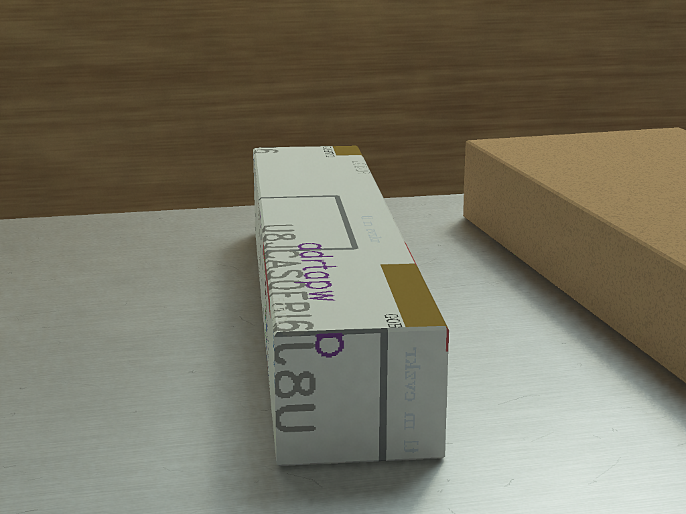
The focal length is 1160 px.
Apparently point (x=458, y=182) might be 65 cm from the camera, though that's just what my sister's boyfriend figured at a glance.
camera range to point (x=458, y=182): 80.1 cm
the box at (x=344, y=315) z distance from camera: 28.7 cm
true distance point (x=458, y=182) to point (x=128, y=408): 51 cm
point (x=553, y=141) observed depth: 48.4 cm
